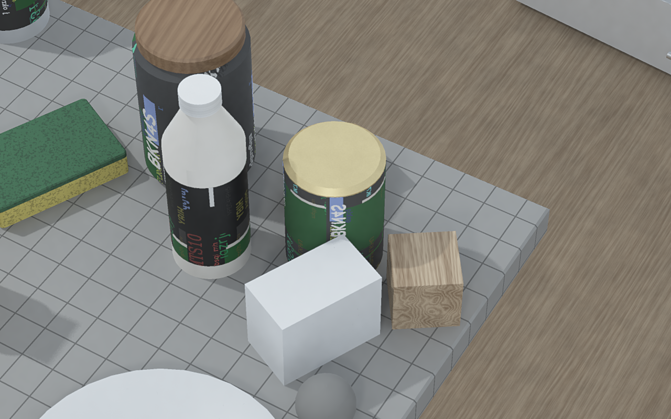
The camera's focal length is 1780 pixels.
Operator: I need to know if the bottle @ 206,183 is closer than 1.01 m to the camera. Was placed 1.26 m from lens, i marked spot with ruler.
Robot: no
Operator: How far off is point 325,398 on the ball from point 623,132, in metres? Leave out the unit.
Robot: 1.51
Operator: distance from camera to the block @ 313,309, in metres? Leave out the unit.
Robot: 1.24
